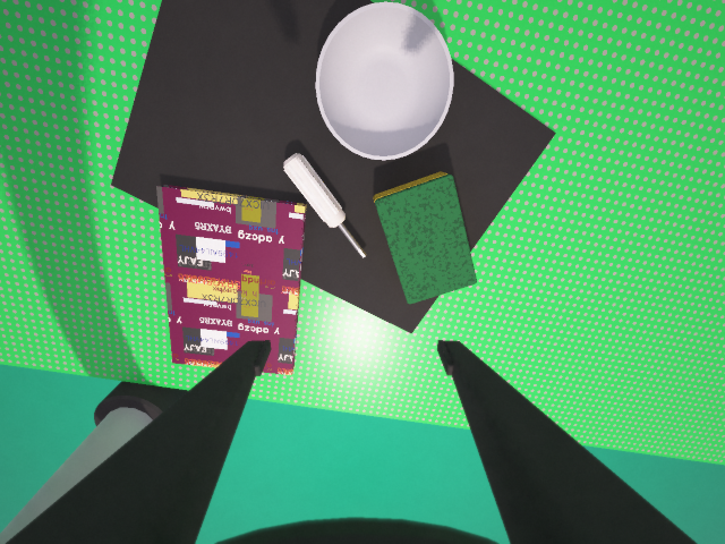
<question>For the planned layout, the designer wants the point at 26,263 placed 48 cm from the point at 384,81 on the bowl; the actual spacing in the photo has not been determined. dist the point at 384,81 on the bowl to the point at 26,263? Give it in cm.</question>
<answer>40.6 cm</answer>
